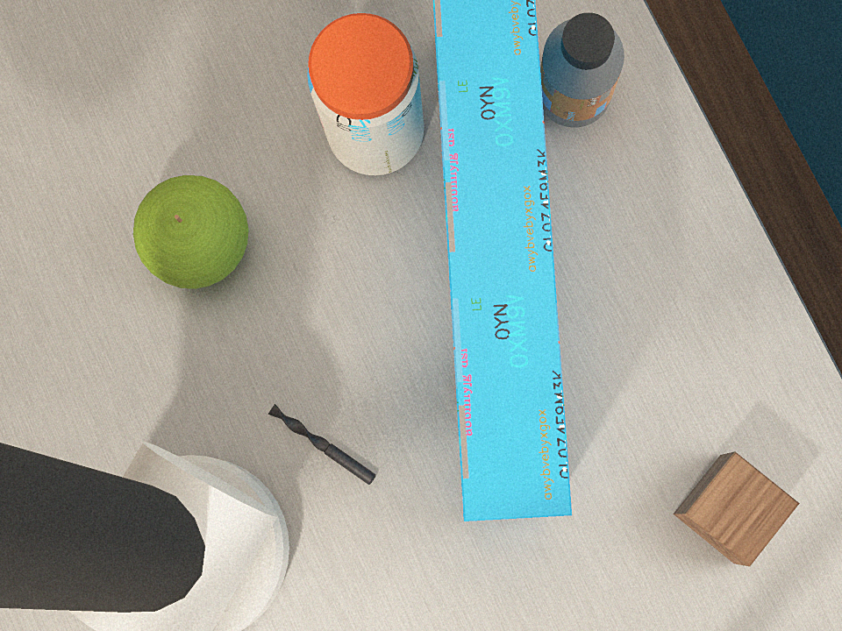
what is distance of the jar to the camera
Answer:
around 72.8 cm
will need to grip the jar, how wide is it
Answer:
around 6 cm
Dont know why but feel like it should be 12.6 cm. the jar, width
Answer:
around 6 cm
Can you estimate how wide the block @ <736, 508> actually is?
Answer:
around 5.2 cm
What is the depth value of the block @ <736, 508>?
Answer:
around 77.2 cm
